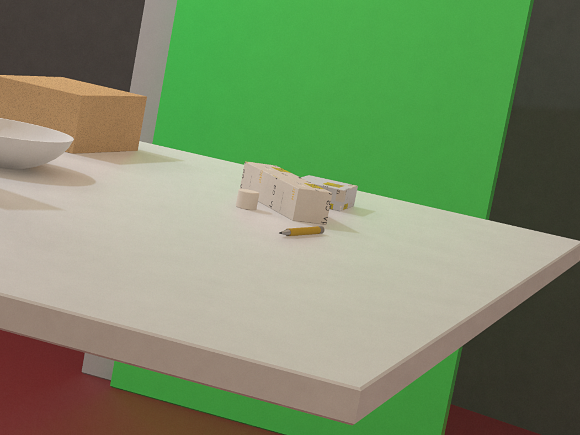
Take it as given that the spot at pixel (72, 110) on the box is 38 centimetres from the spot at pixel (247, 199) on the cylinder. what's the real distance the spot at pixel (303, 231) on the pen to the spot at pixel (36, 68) 386 centimetres
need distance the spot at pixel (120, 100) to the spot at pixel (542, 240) 69 centimetres
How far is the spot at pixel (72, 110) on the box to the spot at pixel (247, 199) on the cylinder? 38 centimetres
